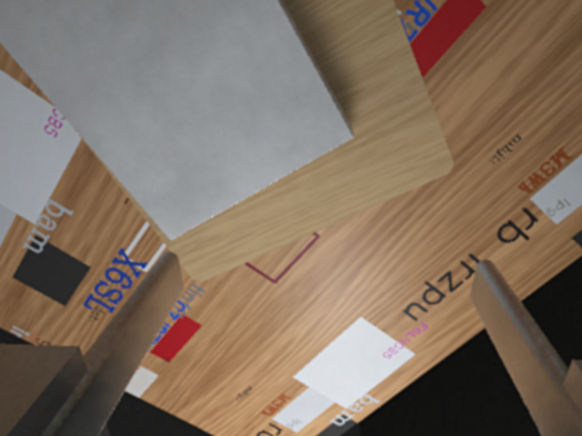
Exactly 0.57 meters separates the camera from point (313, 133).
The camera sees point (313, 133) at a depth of 0.57 meters.
